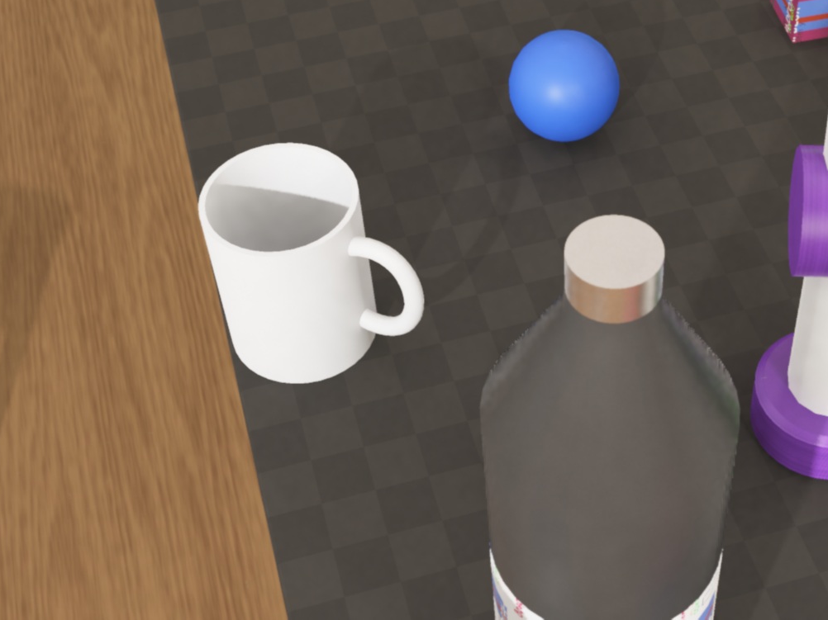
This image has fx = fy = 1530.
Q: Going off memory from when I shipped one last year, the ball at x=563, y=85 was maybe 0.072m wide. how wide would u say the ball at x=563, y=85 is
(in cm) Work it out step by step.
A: Distance ~ 90.8 cm
Endpoints: (518, 55), (609, 116)
Size in pixels = sqrt((609 - 518)**2 + (116 - 55)**2) = 110 px
Actual size = distance * size in pixels / focal length = 90.8 * 110 / 1530 = 6.5 cm
